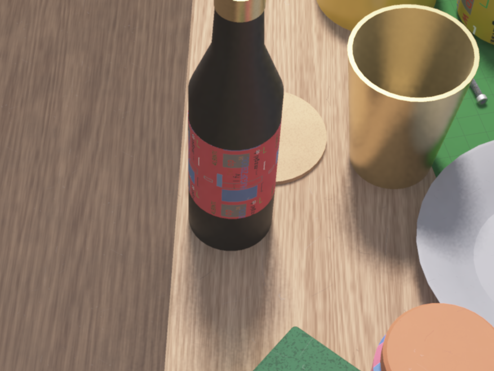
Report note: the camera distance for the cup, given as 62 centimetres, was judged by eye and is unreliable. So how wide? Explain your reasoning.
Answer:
Depth ≈ 82.8 cm
Edge pixels: (348, 69), (453, 119)
Span in the image = sqrt((453 - 348)^2 + (119 - 69)^2) = 116 px
Focal length ≈ 1250 px
Physical span = depth * span in the image / focal length = 82.8 * 116 / 1250 = 7.7 cm
